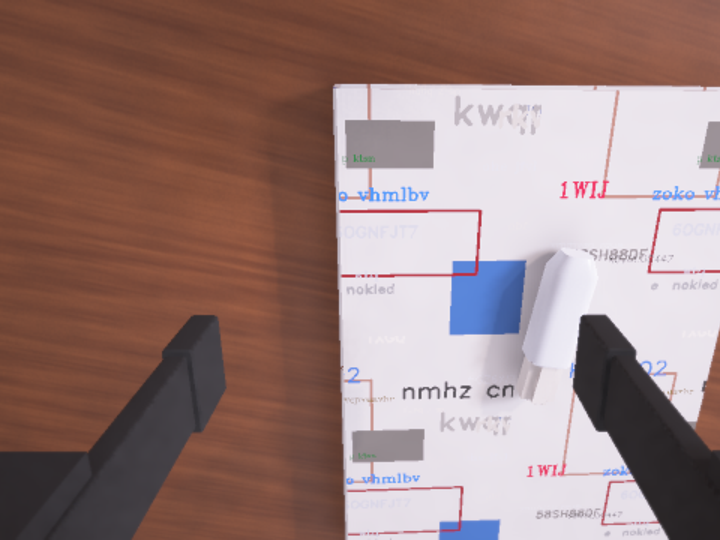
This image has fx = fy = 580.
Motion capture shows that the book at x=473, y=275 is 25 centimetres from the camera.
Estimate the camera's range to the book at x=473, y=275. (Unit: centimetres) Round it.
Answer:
25 centimetres
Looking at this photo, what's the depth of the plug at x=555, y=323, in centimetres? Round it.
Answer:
24 centimetres
